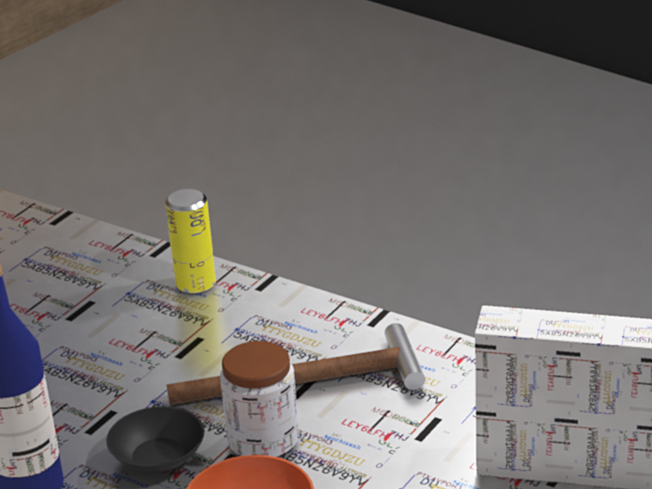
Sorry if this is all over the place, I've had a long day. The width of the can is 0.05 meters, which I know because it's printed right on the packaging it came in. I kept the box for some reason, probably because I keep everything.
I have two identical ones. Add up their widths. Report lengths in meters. 0.1 meters
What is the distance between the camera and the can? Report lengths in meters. 2.18 meters
